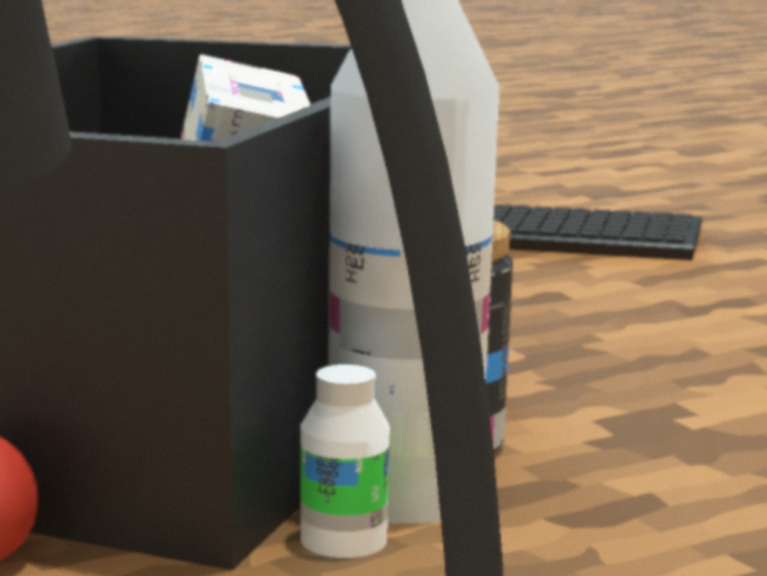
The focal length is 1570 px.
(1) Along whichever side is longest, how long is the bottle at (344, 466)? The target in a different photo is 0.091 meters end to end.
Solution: around 0.101 meters
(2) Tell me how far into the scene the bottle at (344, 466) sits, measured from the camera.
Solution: around 0.814 meters
